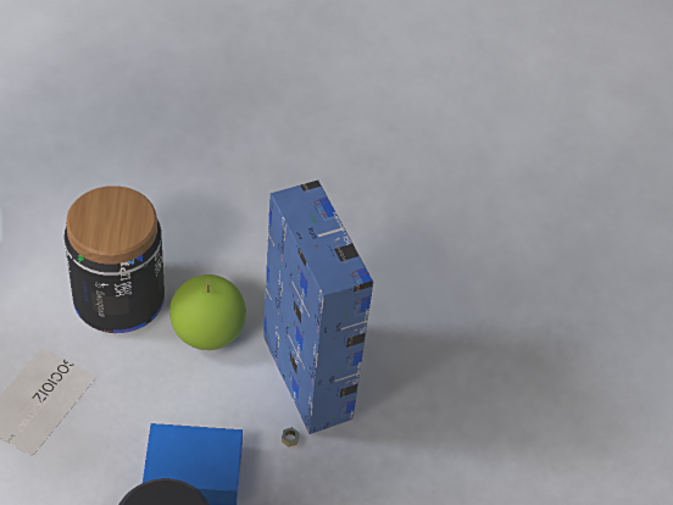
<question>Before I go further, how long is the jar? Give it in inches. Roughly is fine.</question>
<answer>The span of the jar along its longest direction is 5 in.</answer>
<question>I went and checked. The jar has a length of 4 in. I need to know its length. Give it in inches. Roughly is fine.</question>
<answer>The true length of the jar, not its pixel size, is 4 in.</answer>
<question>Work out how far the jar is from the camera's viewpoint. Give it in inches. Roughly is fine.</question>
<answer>The distance from the camera to the jar is 35 in.</answer>
